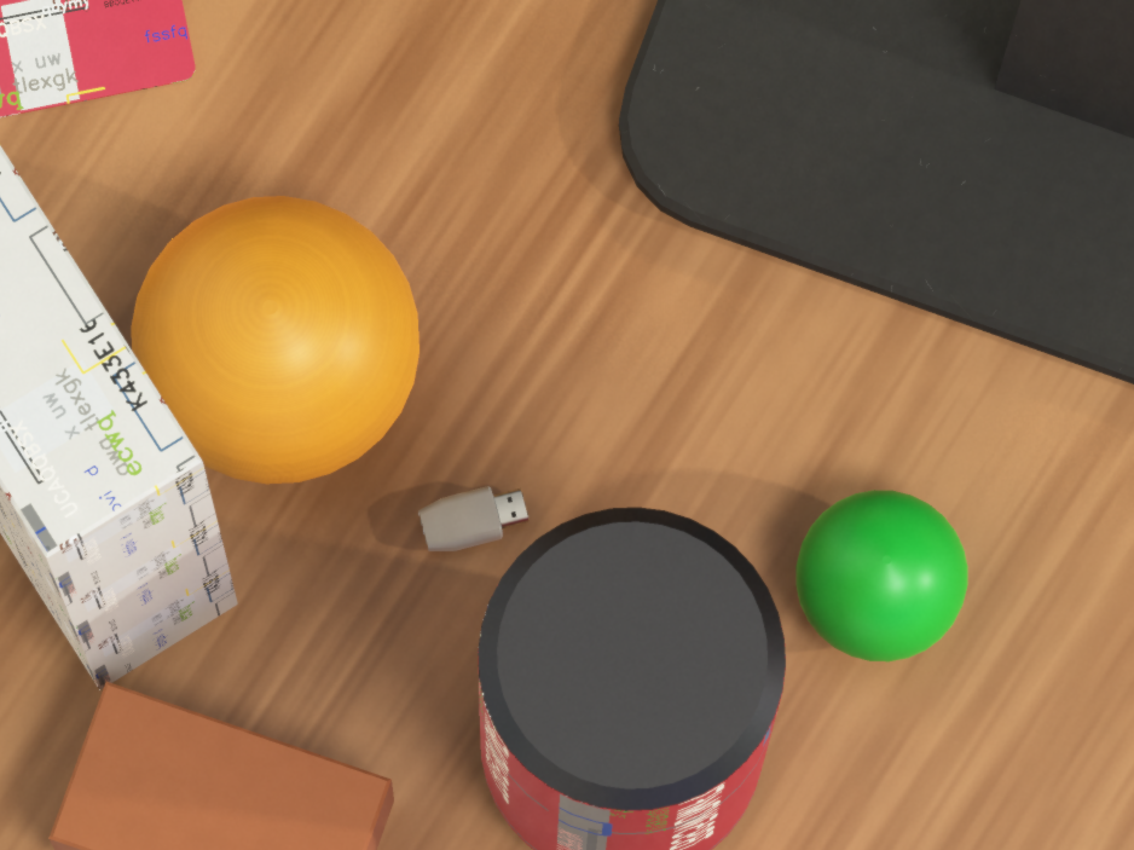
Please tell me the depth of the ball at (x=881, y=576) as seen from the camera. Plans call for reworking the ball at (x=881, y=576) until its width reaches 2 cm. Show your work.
True size: about 3.9 cm
Edge pixels: (806, 538), (957, 613)
Size in the image = sqrt((957 - 806)^2 + (613 - 538)^2) = 169 px
Focal length: about 6020 px
Depth = focal length * true size / size in the image = 6020 * 3.9 / 169 = 138.9 cm
